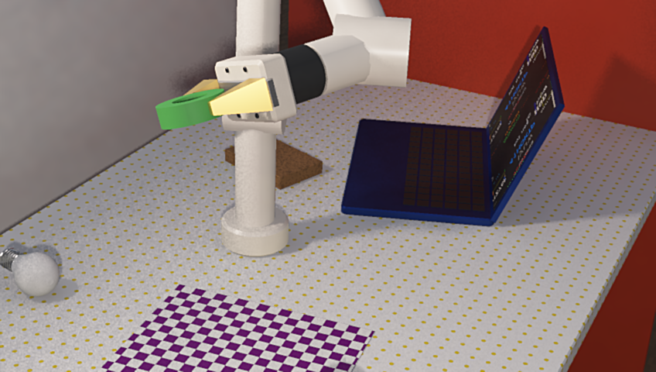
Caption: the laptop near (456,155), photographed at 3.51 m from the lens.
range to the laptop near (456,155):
3.51 m
